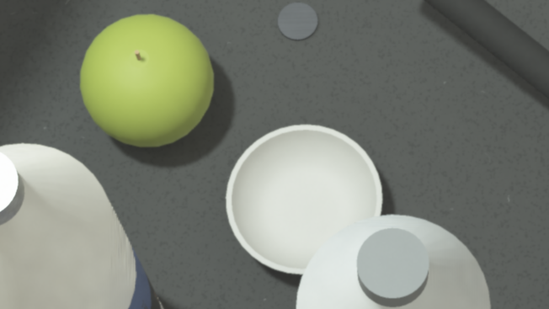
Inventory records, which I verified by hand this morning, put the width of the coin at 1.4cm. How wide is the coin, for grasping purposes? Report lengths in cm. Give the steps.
Real span ≈ 1.4 cm (your figure)
So the width is 1.4 cm.
